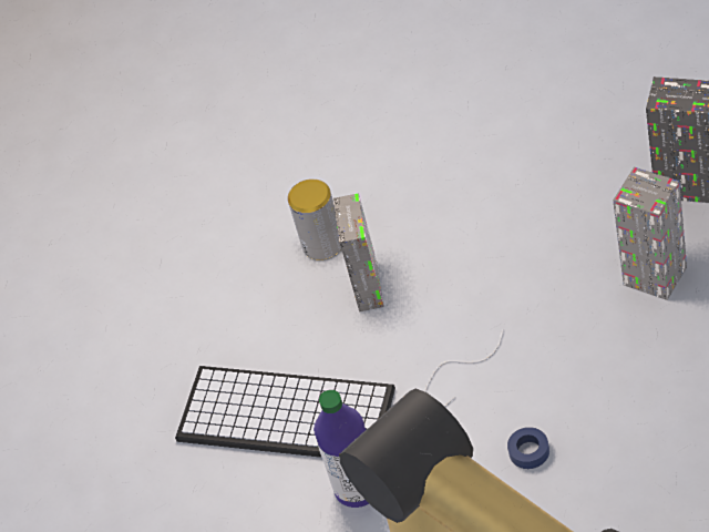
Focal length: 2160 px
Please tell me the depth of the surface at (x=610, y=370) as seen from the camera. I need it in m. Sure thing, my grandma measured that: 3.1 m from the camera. According to the information above, 3.1 m.
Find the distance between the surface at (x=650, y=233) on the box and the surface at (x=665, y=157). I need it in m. 0.2 m
